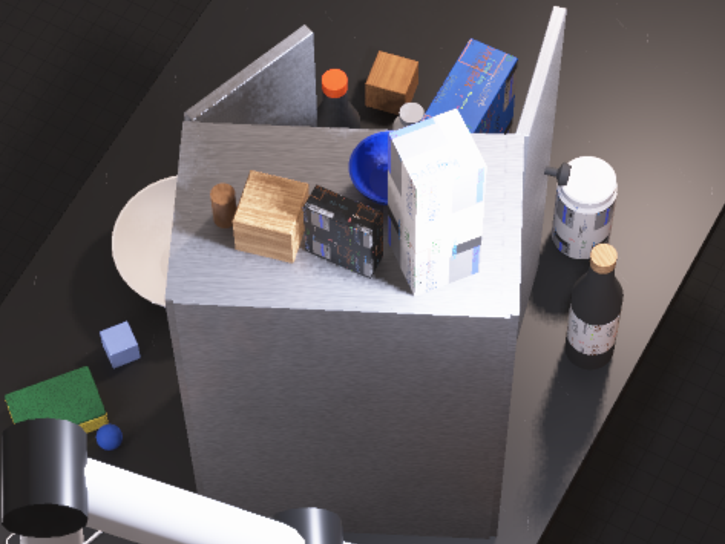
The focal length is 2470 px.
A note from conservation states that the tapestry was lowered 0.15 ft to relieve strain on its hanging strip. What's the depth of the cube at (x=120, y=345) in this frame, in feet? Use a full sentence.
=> The distance between the lens and the cube at (x=120, y=345) is 9.8 ft.
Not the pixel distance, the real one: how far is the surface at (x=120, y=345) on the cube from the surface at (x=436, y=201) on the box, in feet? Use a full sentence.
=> Taking depth into account, the surface at (x=120, y=345) on the cube and the surface at (x=436, y=201) on the box are 2.7 ft apart.
